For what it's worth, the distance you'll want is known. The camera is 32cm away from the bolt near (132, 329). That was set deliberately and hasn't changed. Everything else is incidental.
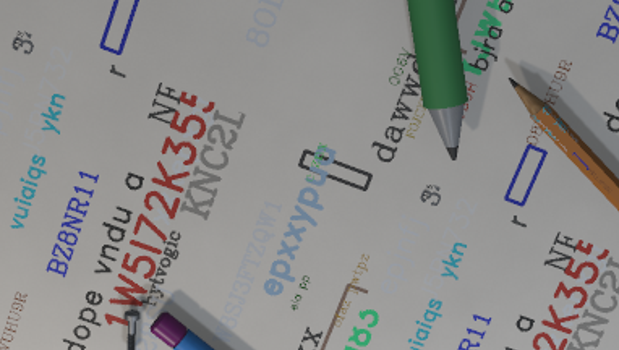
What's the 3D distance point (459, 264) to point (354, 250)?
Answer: 2.9cm
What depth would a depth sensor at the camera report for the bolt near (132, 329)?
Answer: 32cm
